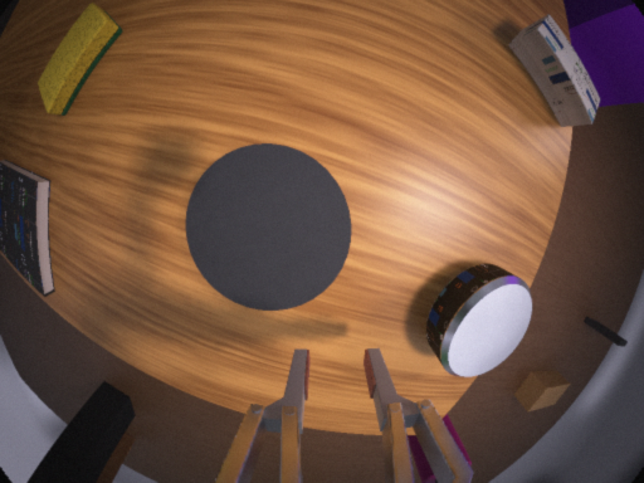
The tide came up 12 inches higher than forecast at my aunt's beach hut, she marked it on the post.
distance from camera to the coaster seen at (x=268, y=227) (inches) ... 5.5
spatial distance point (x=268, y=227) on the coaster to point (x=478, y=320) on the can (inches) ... 5.6
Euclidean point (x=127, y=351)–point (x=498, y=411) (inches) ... 95.9
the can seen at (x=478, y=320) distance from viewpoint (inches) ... 5
